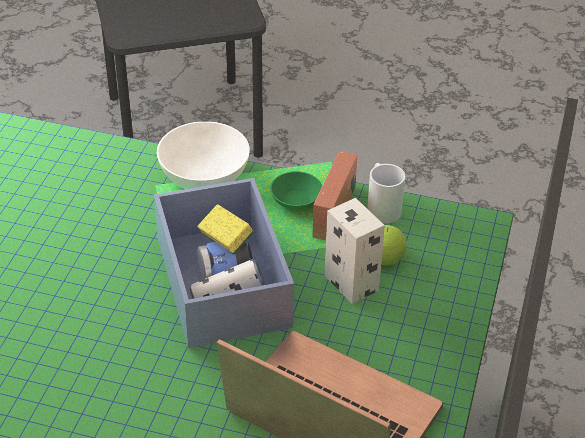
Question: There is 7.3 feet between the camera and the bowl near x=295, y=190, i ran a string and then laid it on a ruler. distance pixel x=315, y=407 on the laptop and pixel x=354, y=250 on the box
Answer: 1.1 feet.

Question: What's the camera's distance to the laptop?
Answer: 5.5 feet.

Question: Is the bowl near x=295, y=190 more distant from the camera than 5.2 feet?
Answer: Yes.

